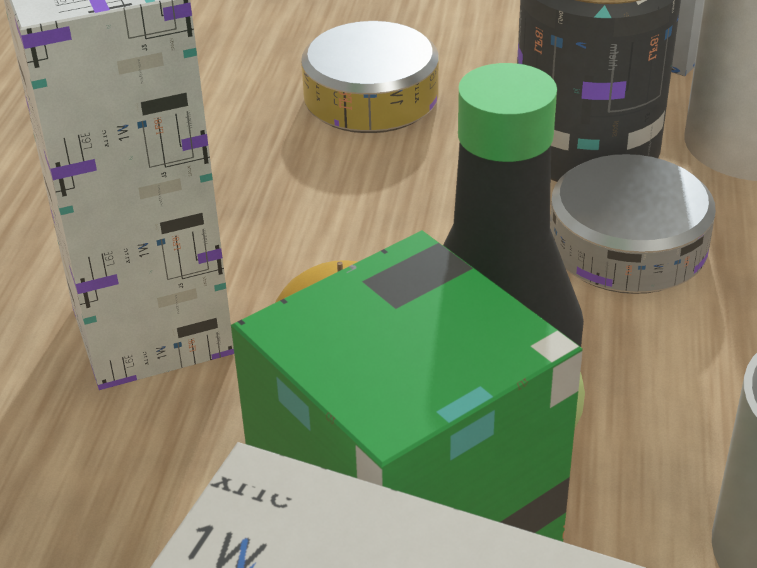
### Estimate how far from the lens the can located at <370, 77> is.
About 793 mm.

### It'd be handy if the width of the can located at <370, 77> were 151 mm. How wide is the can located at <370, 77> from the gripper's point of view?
About 83 mm.

